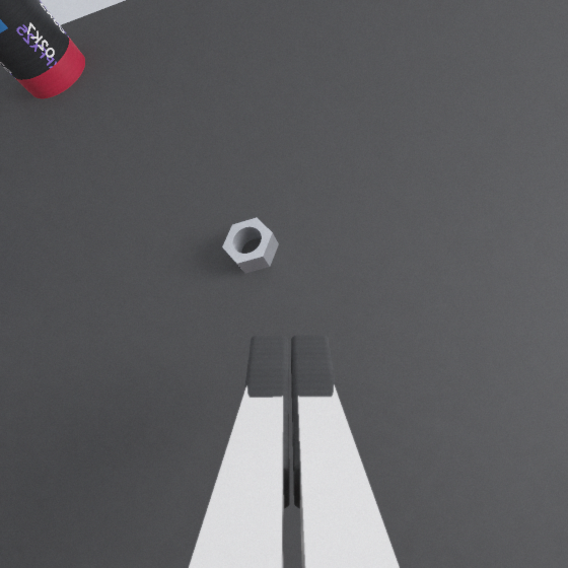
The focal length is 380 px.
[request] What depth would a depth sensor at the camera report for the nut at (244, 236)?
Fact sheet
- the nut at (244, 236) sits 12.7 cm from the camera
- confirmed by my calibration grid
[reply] 12.7 cm
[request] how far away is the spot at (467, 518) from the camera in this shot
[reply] 8.6 cm
